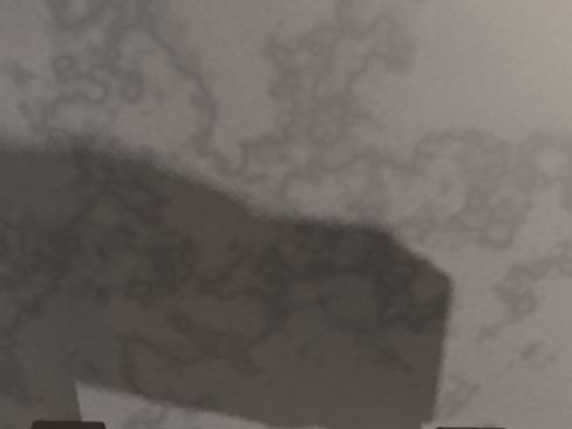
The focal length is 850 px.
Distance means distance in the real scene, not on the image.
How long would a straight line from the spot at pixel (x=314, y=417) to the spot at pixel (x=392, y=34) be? 5.8 centimeters.
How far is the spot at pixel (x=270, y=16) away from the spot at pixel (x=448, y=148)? 2.6 centimeters.
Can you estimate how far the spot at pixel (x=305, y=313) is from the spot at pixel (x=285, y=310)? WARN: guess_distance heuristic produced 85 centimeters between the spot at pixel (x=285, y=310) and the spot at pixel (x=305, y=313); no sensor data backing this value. 0.3 centimeters.
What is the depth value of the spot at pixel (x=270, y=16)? 8.9 centimeters.
